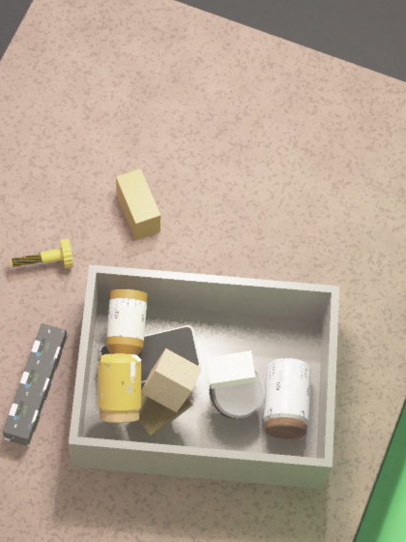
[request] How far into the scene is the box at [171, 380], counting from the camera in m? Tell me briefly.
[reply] I'd estimate 2.14 m.
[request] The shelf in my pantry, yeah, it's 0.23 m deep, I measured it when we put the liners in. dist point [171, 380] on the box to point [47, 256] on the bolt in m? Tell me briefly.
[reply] approx 0.35 m
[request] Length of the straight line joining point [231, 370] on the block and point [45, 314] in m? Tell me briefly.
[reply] Looks like 0.35 m.
